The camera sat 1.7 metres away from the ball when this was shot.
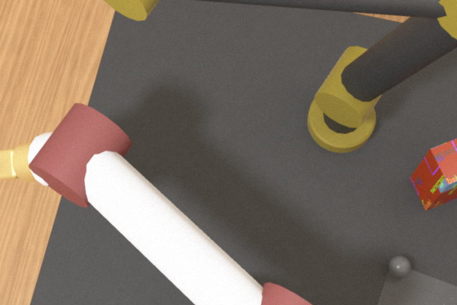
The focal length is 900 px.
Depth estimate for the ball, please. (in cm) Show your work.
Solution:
Distance ≈ 170.0 cm (given)
So the depth is 170.0 cm.
